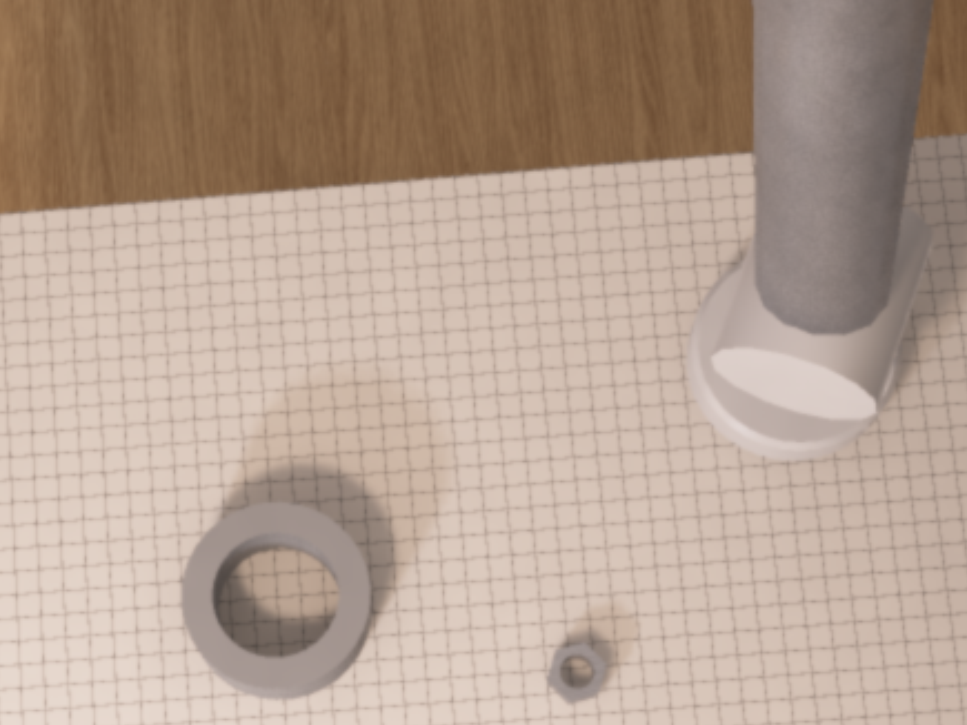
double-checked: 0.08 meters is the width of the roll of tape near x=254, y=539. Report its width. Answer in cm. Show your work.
Actual size = 8.0 cm, as given
Answer: 8.0 cm
